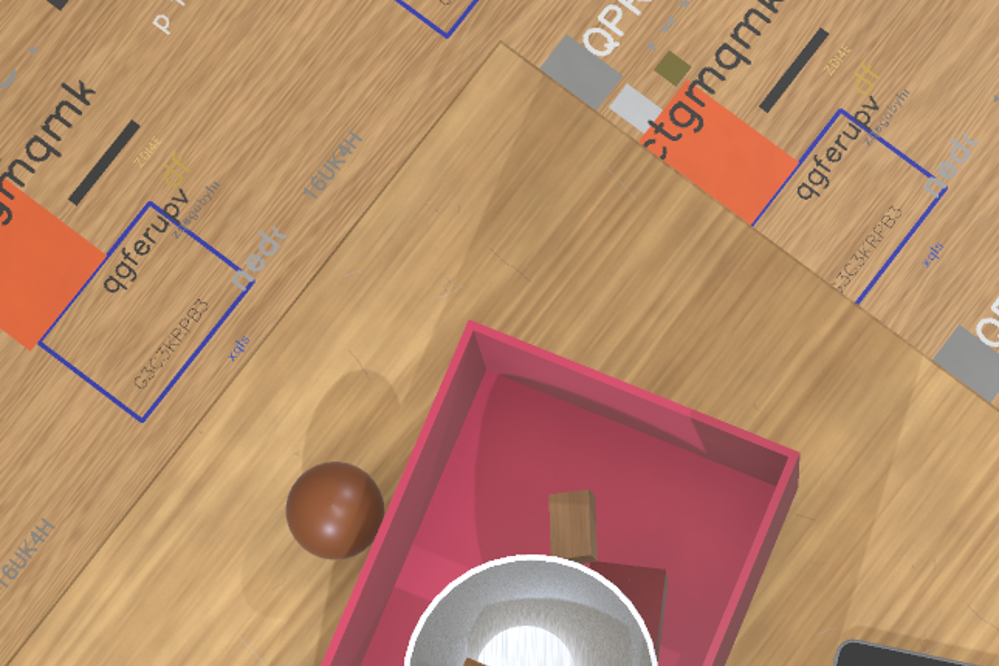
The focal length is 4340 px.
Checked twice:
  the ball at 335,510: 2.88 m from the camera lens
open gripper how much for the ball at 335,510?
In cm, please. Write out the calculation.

Distance from the camera = 288.0 cm (as stated)
Edge pixels: (289, 491), (378, 529)
Apparent span = sqrt((378 - 289)**2 + (529 - 491)**2) = 97 px
Real span = distance from the camera * apparent span / focal length = 288.0 * 97 / 4340 = 6.4 cm
